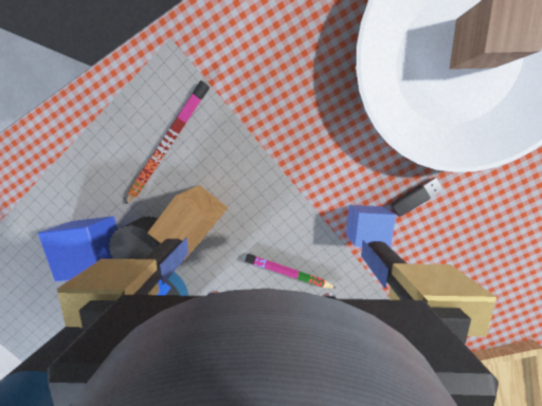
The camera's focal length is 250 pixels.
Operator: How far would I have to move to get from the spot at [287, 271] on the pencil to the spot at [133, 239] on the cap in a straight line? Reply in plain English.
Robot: Close to 13.4 cm.
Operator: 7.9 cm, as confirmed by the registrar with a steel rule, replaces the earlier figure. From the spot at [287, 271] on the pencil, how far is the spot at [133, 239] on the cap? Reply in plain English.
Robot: Straight line: 7.9 cm.
